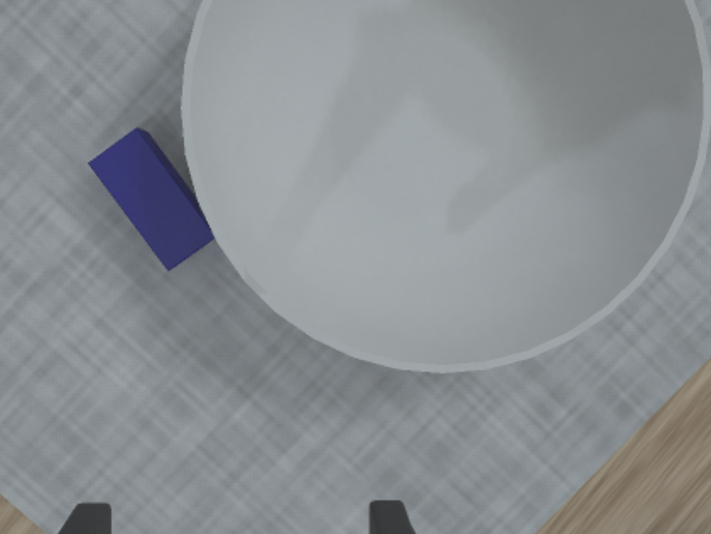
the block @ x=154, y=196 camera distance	221mm.
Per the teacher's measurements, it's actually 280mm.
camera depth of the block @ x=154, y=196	280mm.
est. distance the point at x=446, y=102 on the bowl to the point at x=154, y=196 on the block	161mm.
